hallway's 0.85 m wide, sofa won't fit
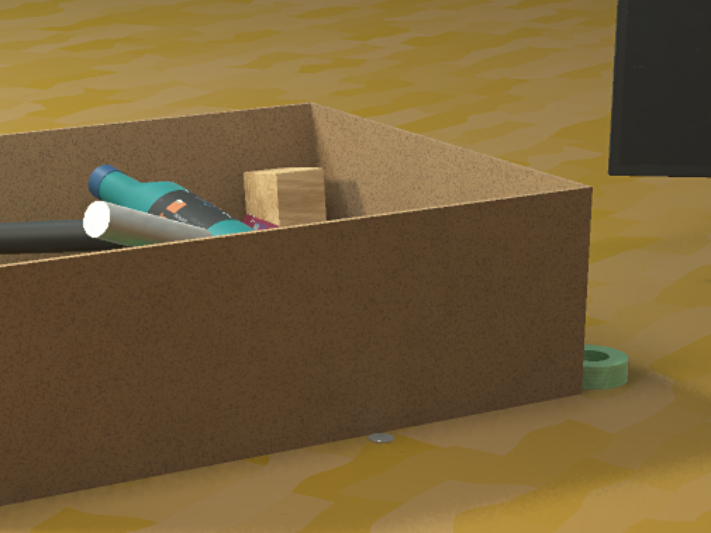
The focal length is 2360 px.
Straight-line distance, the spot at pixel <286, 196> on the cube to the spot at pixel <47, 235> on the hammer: 0.35 m.
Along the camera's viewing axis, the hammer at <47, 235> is 1.78 m out.
